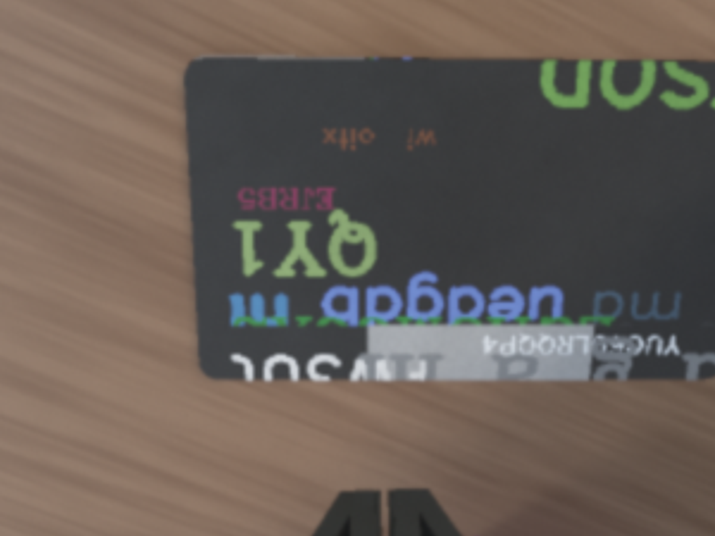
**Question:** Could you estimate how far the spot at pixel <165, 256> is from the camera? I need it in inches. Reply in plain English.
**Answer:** About 7.5 inches.

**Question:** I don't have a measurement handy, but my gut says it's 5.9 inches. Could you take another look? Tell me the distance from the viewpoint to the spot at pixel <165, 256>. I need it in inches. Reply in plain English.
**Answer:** It's roughly 7.5 inches from the lens.

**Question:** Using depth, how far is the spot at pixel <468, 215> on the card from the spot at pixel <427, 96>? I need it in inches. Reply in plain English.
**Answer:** The distance is about 0.8 inches.

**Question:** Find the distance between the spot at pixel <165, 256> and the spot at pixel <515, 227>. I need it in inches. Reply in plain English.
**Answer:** It's about 2.1 inches.

